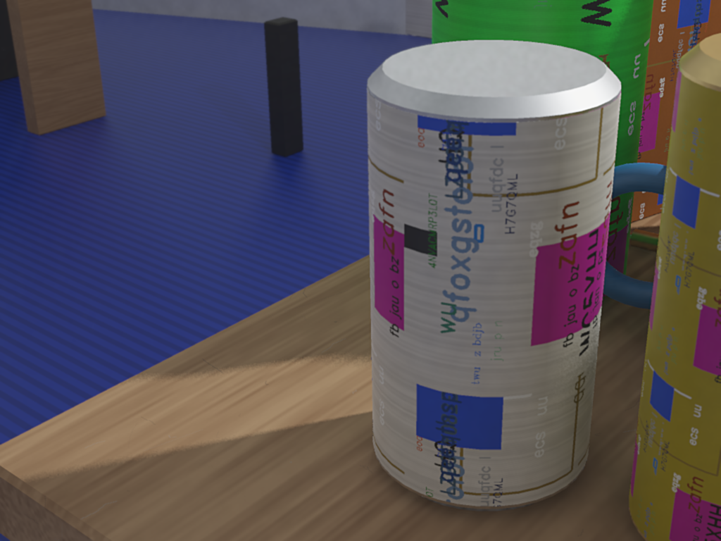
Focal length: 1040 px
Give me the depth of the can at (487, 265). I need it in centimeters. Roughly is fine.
About 26 centimeters from the camera.
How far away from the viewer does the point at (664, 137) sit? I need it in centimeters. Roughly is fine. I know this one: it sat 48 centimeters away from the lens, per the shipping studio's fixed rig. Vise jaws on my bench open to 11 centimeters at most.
That's 48 centimeters.
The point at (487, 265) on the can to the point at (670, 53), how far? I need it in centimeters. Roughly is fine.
I get 25 centimeters.
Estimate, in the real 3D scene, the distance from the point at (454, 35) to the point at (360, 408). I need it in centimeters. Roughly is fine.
Straight line: 14 centimeters.
